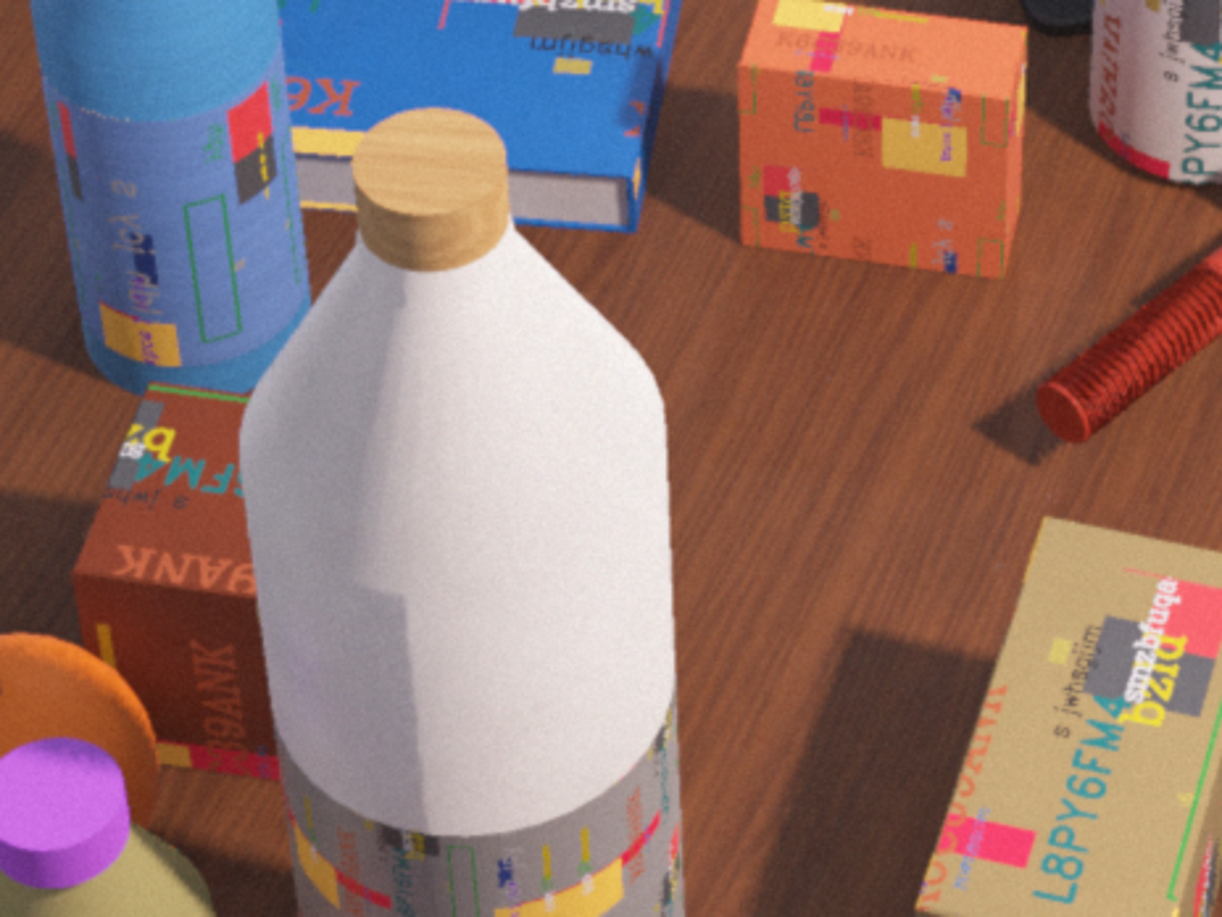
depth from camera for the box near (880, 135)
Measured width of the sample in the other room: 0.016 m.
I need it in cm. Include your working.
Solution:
Real size ≈ 7.9 cm
Edge pixels: (742, 118), (1019, 154)
Size in pixels = √((1019 - 742)² + (154 - 118)²) = 279 px
Focal length ≈ 4550 px
Depth = focal length · real size / size in pixels = 4550 · 7.9 / 279 = 128.8 cm
